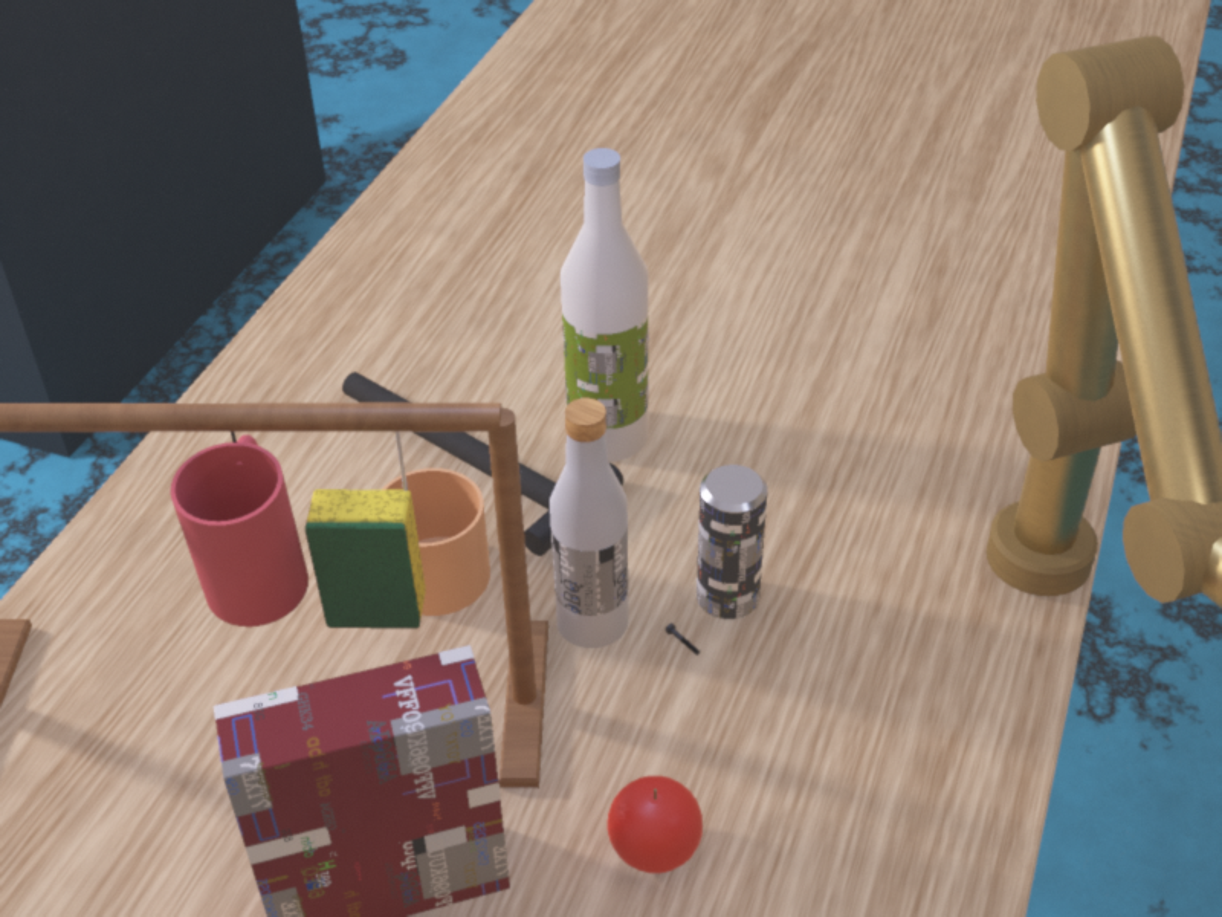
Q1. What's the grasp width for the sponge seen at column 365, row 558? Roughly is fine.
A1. 7 cm

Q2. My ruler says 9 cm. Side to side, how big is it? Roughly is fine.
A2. 9 cm

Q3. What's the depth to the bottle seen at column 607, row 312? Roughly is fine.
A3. 158 cm

